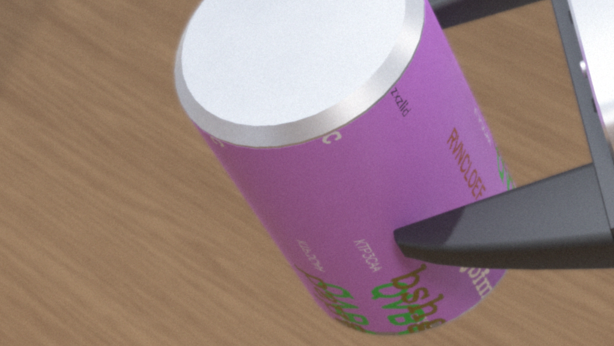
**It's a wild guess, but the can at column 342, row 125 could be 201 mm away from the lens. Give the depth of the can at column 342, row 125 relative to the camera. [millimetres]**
474

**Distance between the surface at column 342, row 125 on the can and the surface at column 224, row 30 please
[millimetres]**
52

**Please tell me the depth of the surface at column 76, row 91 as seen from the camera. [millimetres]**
2899

